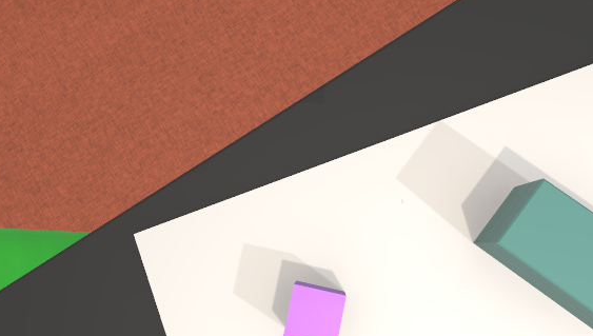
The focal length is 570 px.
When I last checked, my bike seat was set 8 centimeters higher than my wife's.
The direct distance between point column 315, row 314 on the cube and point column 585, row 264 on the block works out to 12 centimeters.
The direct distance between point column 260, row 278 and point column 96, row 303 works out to 9 centimeters.
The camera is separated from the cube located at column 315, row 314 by 27 centimeters.
